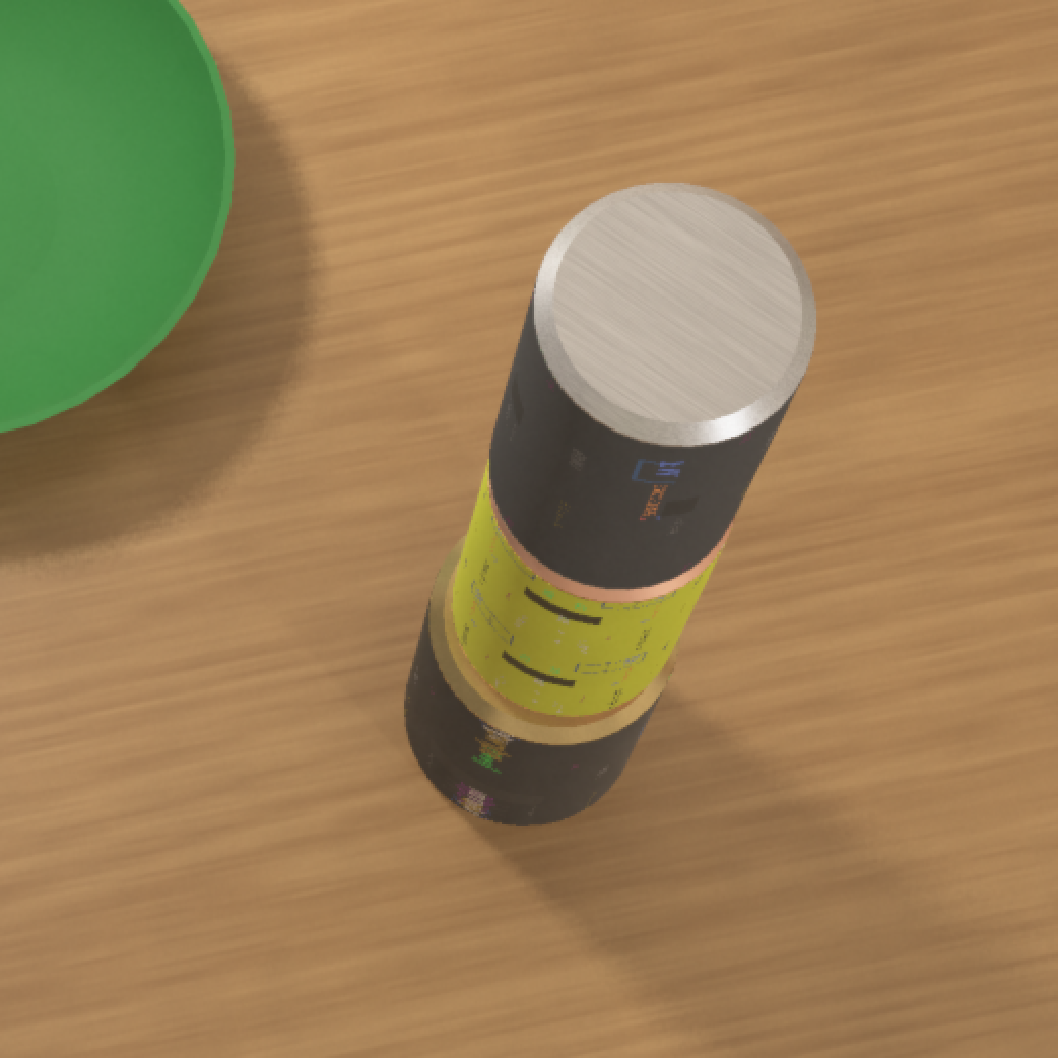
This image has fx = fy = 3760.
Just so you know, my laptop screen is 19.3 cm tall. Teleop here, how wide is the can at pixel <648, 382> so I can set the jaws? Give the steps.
Depth ~ 88.0 cm
Edge pixels: (524, 326), (769, 446)
Size in the image = sqrt((769 - 524)**2 + (446 - 326)**2) = 273 px
True size = depth * size in the image / focal length = 88.0 * 273 / 3760 = 6.4 cm
